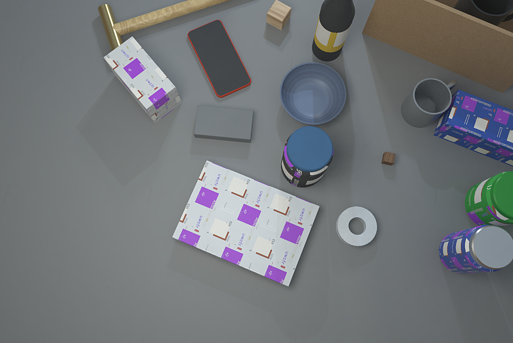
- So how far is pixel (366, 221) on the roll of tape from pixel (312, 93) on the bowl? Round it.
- It comes to 27 cm.
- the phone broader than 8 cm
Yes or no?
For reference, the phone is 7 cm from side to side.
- No.
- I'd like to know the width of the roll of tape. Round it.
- 7 cm wide.
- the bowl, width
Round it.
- 12 cm wide.
